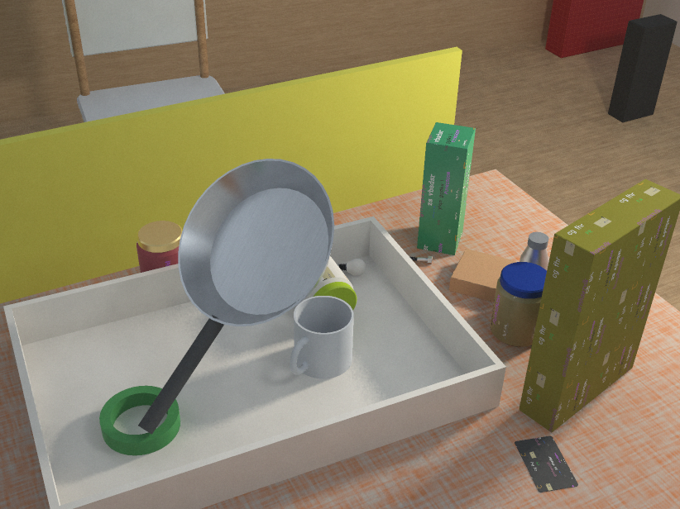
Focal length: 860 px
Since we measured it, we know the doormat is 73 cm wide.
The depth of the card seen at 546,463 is 112.6 cm.
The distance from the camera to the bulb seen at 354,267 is 142.2 cm.
